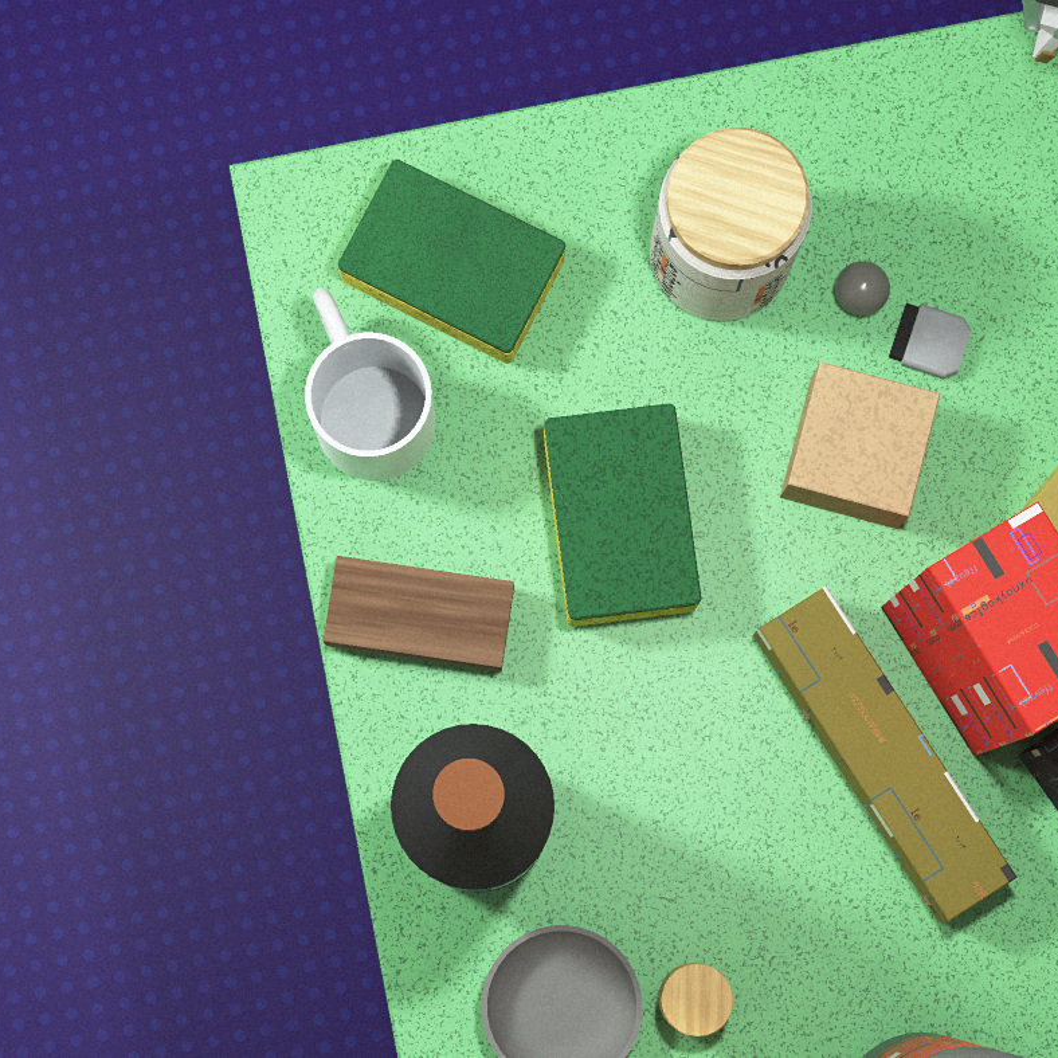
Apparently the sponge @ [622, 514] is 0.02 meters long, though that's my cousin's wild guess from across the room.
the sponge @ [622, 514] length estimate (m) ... 0.11
